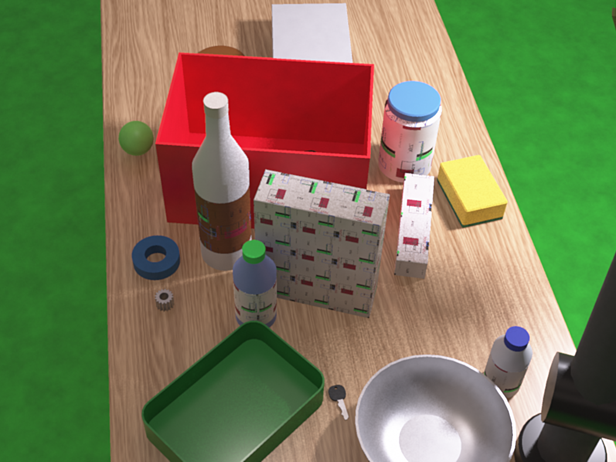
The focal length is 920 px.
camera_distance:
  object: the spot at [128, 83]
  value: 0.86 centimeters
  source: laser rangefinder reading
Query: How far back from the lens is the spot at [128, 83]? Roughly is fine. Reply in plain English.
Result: About 161 centimeters, going by the photo. Is 0.86 centimeters a typo?
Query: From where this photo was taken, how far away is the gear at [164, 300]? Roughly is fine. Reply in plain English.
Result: Around 129 centimeters.
